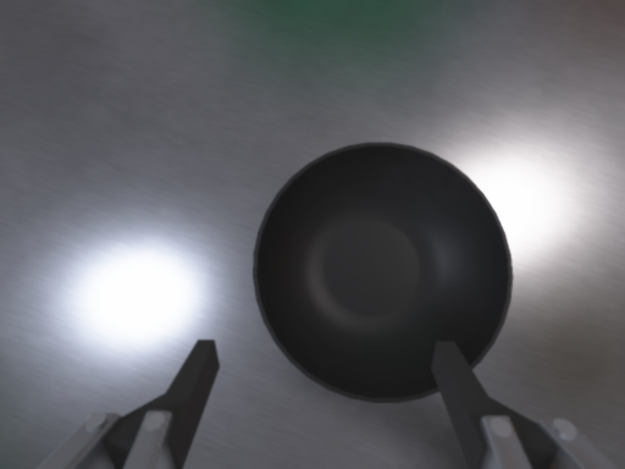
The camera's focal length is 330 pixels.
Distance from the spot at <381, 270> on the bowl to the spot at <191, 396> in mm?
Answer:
The distance is about 198 millimeters.
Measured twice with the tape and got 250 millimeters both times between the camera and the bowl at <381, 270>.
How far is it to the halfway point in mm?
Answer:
That comes to 125 millimeters.
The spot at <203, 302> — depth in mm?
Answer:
The depth is 252 millimeters.
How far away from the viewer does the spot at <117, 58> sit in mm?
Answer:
That's 278 millimeters.
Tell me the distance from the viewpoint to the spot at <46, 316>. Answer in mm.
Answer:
Depth: 251 millimeters.
